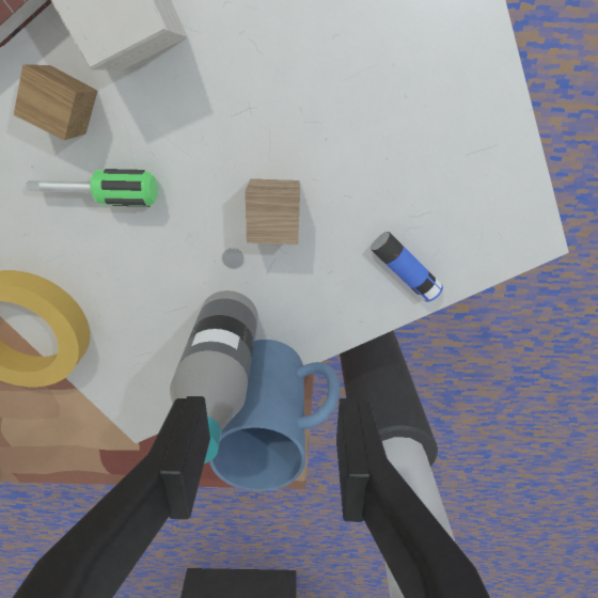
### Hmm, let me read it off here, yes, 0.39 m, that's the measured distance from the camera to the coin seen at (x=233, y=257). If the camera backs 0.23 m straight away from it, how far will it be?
That comes to 0.62 m.

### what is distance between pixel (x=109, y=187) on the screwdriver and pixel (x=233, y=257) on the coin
0.12 m

